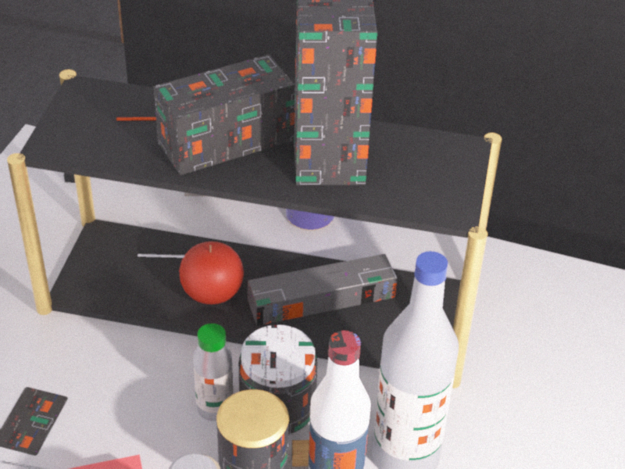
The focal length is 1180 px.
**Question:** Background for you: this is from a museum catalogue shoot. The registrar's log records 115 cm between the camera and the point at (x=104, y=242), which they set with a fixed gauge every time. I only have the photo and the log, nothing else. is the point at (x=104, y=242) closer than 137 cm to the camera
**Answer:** Yes.

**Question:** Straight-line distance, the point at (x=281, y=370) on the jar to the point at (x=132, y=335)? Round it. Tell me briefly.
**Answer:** 18 cm

